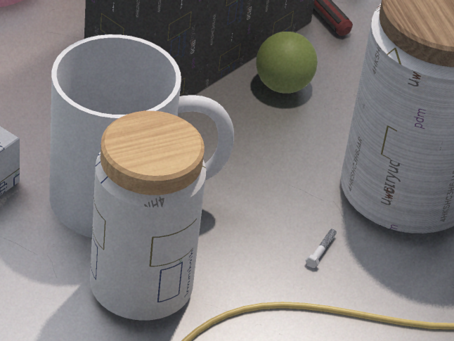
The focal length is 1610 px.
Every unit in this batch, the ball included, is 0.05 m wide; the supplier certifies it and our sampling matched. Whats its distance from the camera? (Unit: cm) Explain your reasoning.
Actual span ≈ 5.0 cm (your figure)
Edges: (264, 84), (308, 41)
Span in pixels = √((308 - 264)² + (84 - 41)²) = 62 px
Distance = focal length × actual span / span in pixels = 1610 × 5.0 / 62 = 129.8 cm
